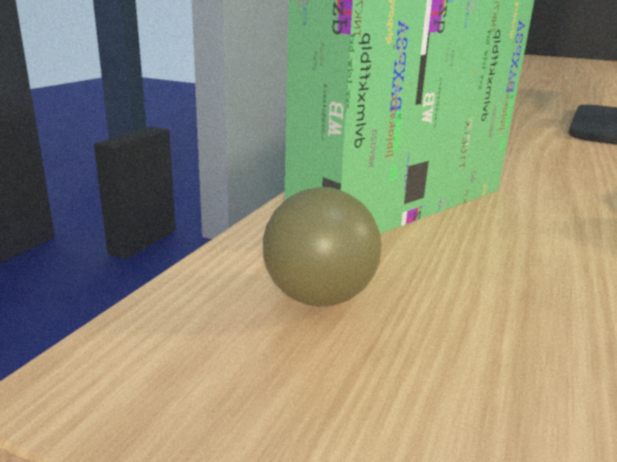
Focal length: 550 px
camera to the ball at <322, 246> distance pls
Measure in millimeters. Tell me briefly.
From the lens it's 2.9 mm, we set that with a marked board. I think there's been a mix-up: it looks like 248 mm, not 2.9 mm.
